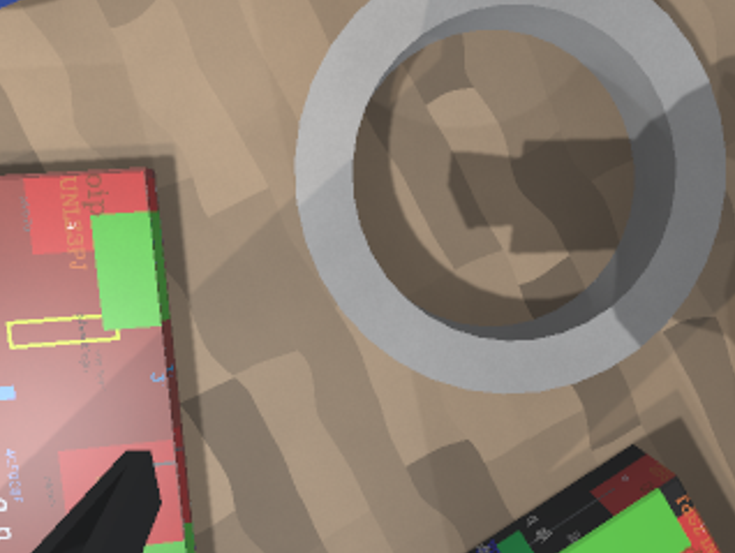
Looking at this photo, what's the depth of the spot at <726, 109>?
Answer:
7.9 inches
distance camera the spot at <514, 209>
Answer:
7.9 inches
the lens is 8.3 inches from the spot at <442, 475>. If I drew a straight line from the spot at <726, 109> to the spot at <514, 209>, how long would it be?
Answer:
2.6 inches
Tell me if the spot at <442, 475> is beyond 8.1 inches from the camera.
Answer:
Yes
